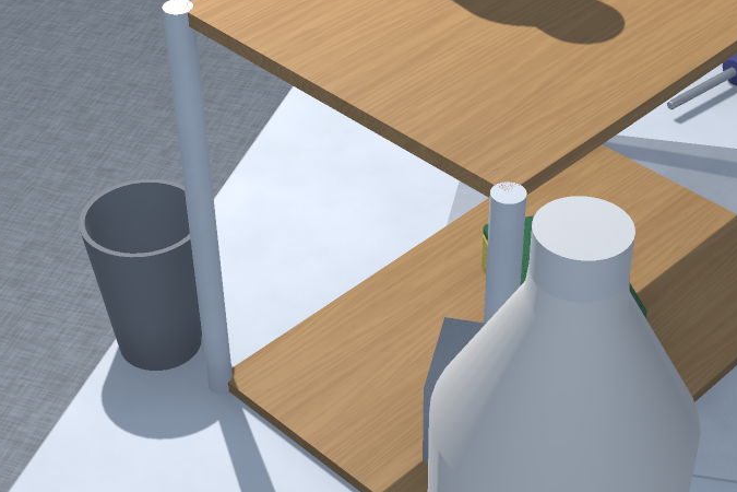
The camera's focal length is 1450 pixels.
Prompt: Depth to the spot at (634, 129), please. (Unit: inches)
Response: 39 inches

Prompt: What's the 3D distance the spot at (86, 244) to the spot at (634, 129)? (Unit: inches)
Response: 16 inches

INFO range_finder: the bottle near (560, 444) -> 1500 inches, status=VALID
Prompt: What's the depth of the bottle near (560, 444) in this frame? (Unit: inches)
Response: About 17 inches, going by the photo. Is 1500 inches a typo?

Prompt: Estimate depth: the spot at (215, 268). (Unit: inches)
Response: 30 inches

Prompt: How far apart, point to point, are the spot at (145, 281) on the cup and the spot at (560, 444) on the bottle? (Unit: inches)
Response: 15 inches

